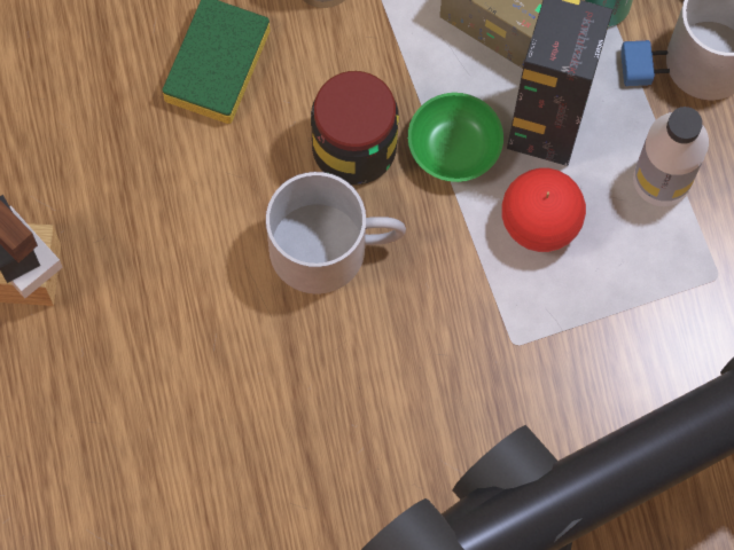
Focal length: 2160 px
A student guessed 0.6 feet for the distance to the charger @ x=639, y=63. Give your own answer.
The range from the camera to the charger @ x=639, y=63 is 6.7 feet.
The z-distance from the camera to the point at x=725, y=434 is 5.8 feet.
